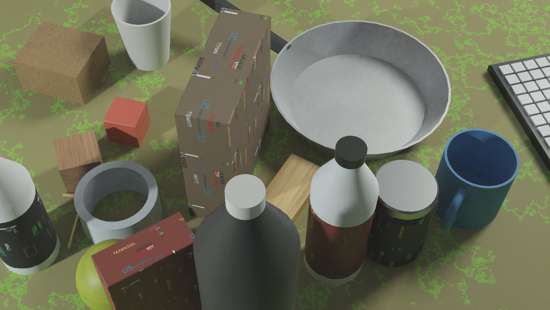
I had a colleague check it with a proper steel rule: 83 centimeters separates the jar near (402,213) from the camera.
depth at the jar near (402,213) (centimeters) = 83
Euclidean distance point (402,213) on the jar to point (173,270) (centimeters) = 27
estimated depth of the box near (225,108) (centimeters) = 81
